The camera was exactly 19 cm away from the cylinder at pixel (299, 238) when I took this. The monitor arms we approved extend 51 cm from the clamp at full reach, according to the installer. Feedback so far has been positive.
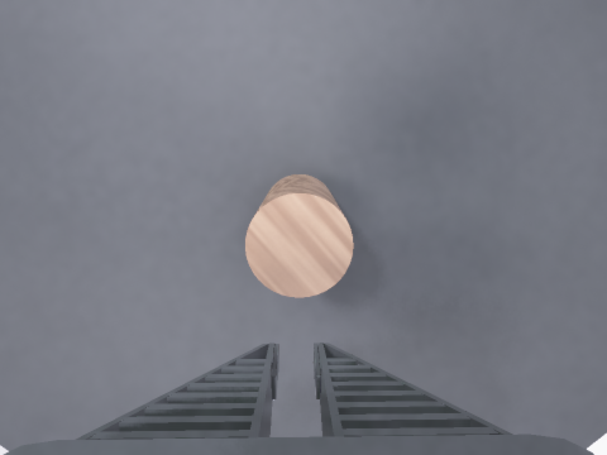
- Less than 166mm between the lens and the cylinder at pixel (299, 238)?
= No
